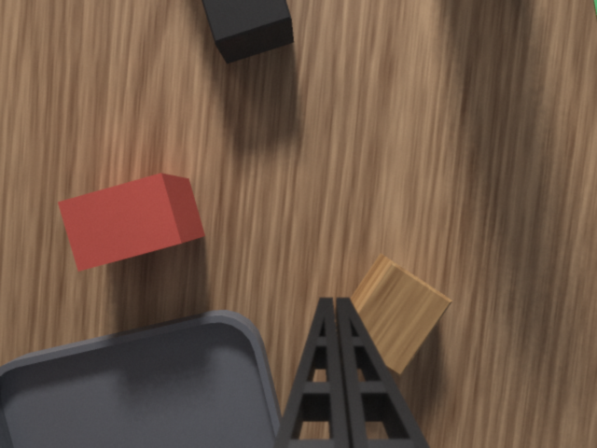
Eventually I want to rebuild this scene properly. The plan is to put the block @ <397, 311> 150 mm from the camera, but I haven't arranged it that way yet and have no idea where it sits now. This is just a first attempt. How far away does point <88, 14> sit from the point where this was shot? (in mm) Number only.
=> 216
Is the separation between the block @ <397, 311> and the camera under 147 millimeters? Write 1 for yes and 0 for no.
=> 0
